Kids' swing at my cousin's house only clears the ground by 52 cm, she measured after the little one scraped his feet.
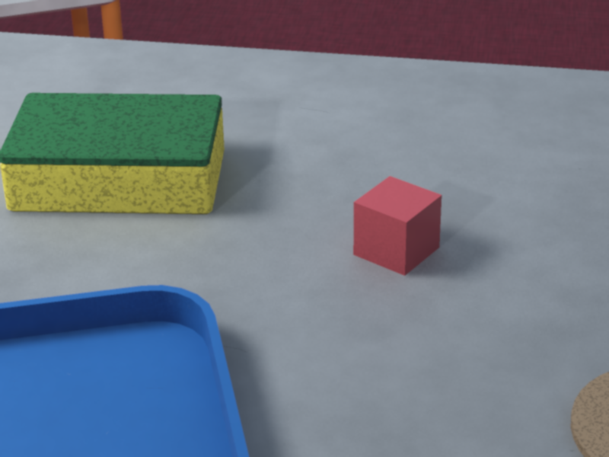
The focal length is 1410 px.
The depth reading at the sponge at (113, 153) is 76 cm.
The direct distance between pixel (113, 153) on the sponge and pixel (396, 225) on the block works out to 16.2 cm.
